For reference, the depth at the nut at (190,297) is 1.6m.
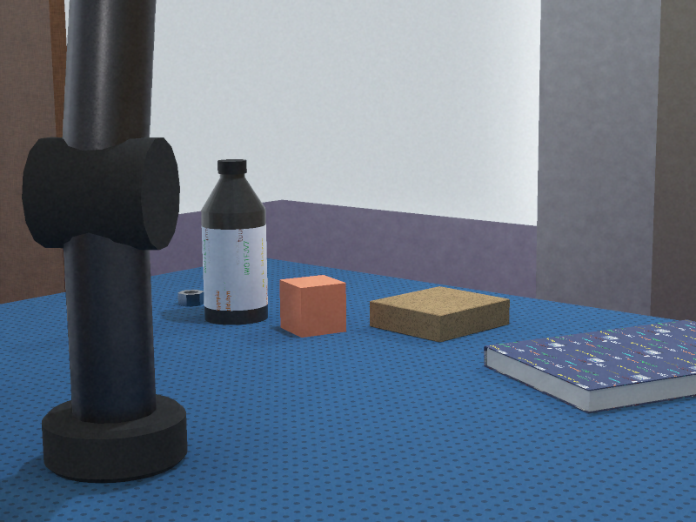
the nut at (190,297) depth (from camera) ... 1.6m.
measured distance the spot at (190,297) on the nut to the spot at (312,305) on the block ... 0.252m.
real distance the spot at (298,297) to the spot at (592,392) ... 0.433m.
